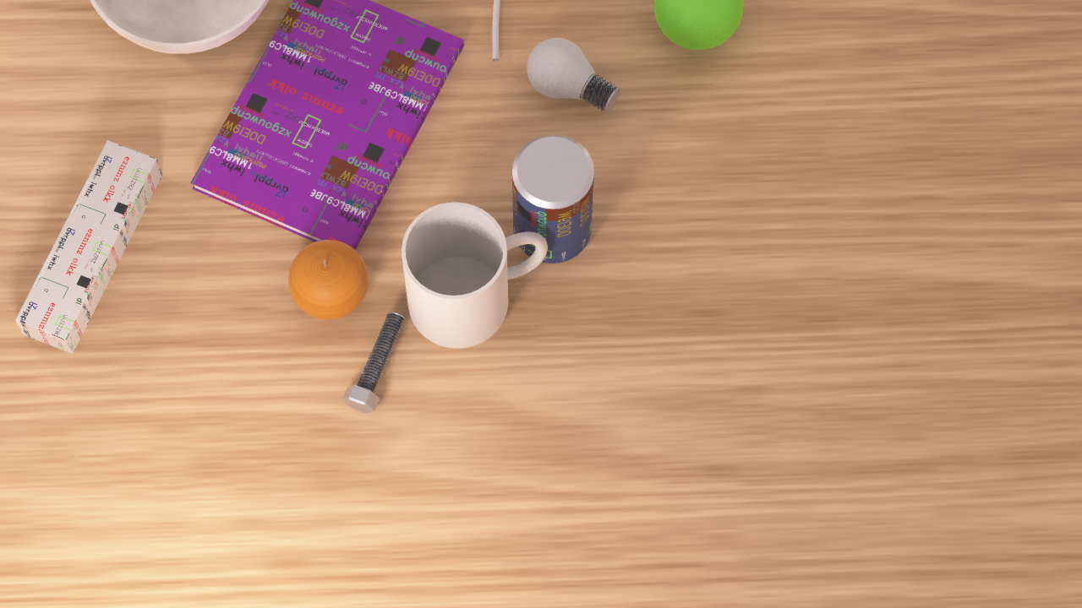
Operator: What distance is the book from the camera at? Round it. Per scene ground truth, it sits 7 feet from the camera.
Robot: 7 feet
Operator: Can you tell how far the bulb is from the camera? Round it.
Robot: roughly 7 feet
